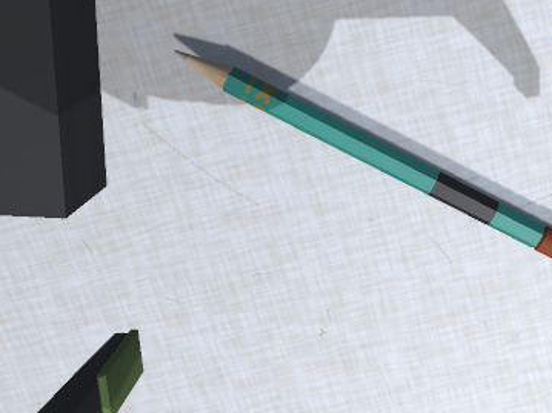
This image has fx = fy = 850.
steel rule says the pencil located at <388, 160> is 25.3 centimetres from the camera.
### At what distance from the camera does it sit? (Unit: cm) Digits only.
25.3

